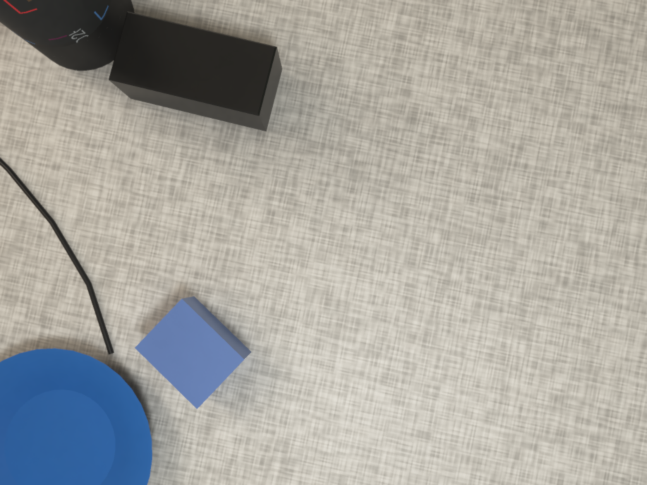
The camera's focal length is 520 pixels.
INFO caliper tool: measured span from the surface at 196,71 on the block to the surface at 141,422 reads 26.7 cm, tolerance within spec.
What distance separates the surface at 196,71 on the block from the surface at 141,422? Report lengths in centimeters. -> 26.7 cm
